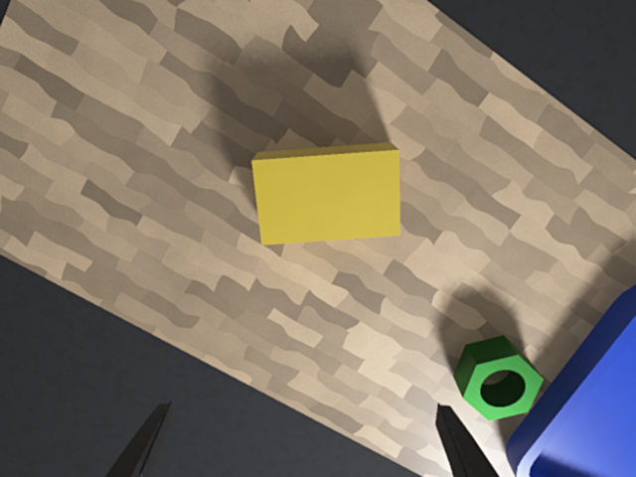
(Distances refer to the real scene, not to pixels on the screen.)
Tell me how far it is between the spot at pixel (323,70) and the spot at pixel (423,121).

5.4cm

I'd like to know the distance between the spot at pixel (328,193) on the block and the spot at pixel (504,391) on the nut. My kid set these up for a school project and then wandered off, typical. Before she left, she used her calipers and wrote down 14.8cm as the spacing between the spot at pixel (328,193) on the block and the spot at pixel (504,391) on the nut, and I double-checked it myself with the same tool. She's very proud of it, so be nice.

14.8cm

